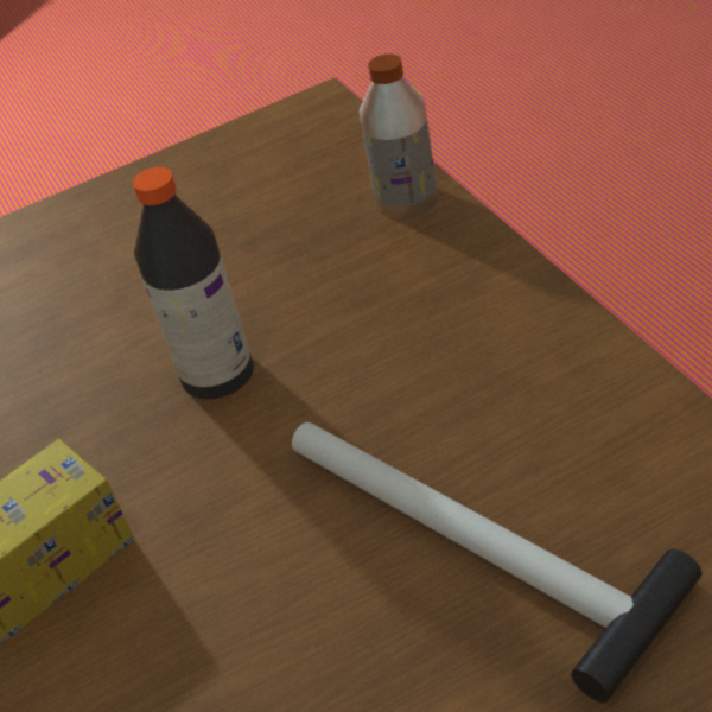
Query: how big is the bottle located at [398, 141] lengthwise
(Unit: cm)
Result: 16 cm
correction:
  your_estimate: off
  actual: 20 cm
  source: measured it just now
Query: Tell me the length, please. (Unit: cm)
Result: 20 cm
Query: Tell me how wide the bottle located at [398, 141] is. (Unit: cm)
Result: 7 cm
